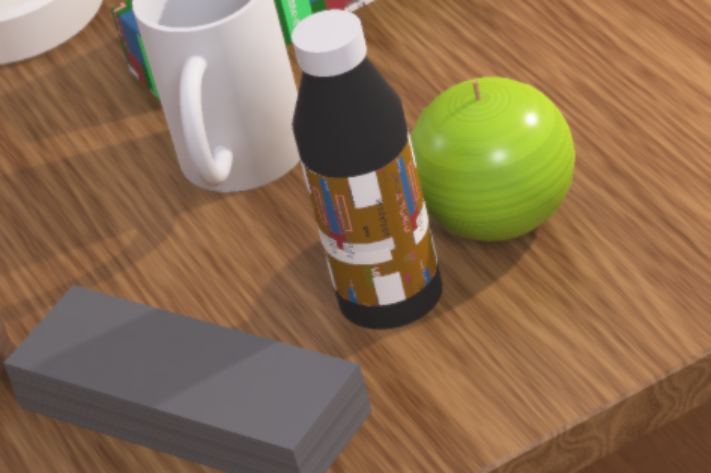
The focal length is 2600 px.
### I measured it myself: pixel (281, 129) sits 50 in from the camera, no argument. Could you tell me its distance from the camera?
50 in

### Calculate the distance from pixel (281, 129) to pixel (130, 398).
7.6 in

